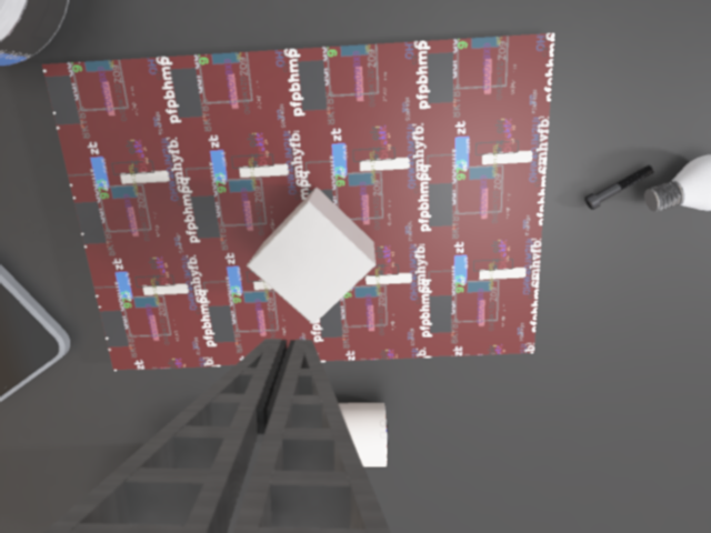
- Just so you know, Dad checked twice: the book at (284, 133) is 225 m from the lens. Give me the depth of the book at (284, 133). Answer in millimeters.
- It looks closer to 225 mm, so I'd double-check that 225 m.
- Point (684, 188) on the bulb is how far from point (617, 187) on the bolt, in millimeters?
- 27 mm
